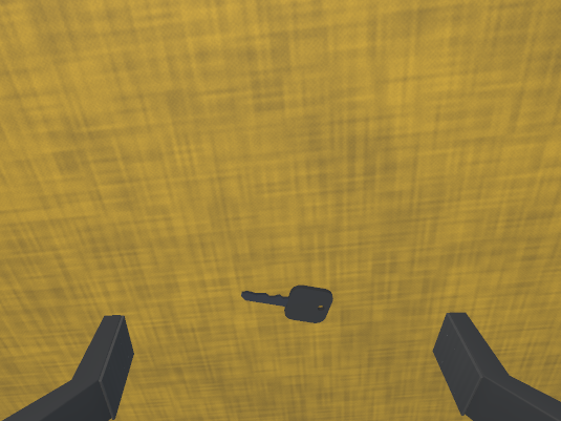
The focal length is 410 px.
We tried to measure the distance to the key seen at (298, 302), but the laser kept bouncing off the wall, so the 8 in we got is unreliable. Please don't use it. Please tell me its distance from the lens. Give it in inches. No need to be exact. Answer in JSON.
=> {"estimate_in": 9}
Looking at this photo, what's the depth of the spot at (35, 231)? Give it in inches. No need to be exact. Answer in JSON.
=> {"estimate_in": 8}
